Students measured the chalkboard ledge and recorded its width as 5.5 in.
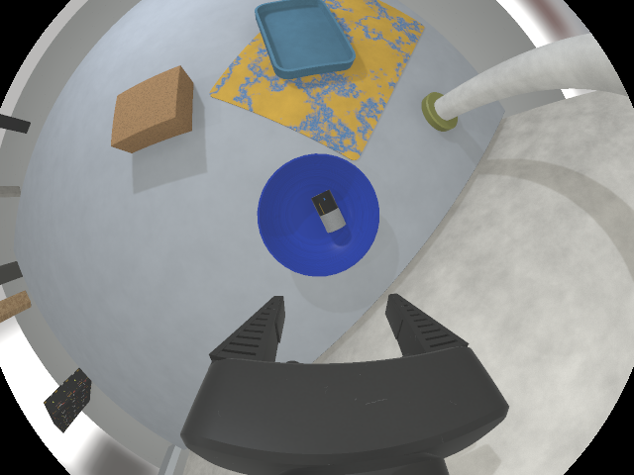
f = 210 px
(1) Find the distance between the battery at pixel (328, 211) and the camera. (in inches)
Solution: about 12.5 in
